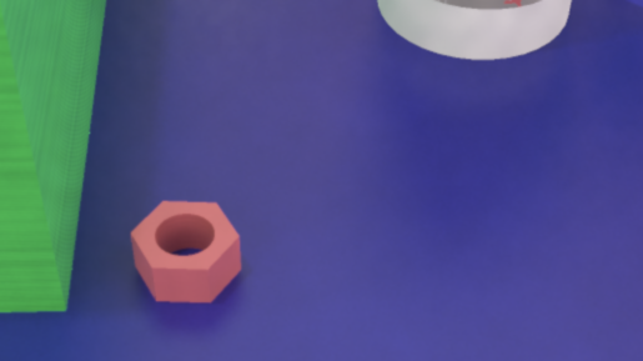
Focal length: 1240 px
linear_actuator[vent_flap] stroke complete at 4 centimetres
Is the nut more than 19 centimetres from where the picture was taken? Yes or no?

yes

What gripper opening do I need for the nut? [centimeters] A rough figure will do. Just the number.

2

